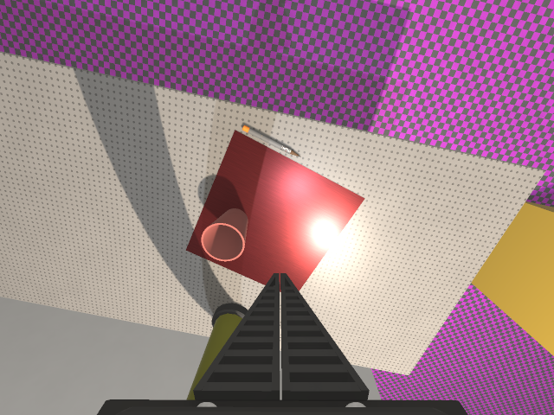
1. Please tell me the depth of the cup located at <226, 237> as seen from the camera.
39.8 centimeters
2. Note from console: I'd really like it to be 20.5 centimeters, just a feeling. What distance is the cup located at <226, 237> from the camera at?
39.8 centimeters
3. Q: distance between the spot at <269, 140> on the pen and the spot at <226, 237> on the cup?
18.7 centimeters
